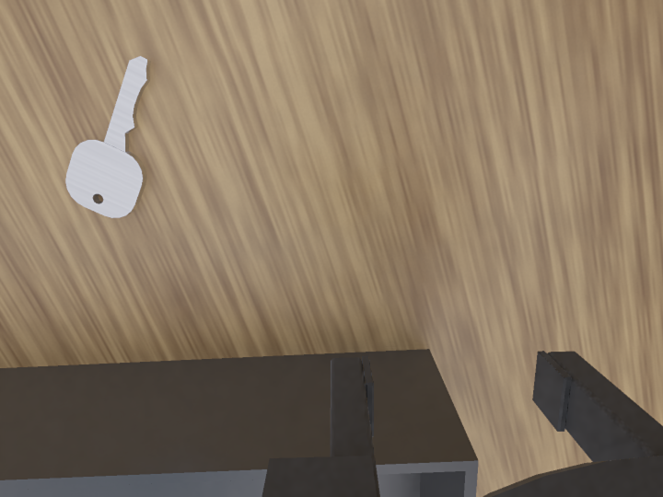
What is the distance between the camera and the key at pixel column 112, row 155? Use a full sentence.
The depth of the key at pixel column 112, row 155 is 5.8 inches.
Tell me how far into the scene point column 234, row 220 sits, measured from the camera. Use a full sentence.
The depth of point column 234, row 220 is 6.2 inches.
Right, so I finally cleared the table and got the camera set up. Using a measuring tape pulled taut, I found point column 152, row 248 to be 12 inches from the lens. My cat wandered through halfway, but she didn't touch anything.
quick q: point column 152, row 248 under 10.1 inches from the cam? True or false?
False.
